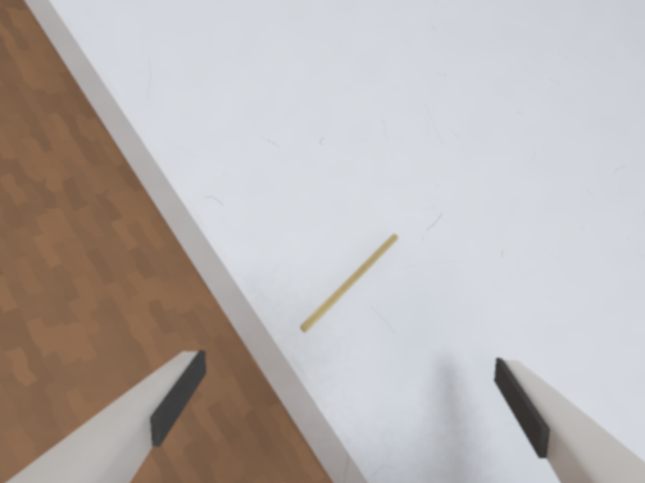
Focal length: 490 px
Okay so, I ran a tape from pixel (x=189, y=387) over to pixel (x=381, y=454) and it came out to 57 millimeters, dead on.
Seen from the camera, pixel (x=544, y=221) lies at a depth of 206 millimeters.
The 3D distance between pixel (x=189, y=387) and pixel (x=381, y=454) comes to 57 millimeters.
